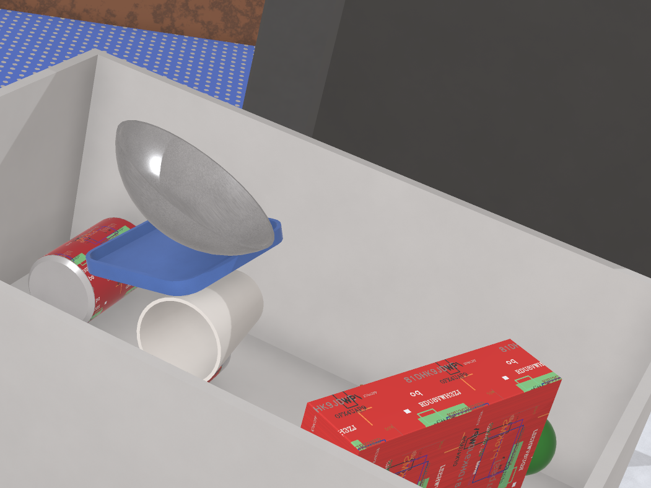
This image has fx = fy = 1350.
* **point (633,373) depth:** 115.7 centimetres
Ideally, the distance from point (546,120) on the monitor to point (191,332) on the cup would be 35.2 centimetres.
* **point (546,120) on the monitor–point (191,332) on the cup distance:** 38.5 centimetres
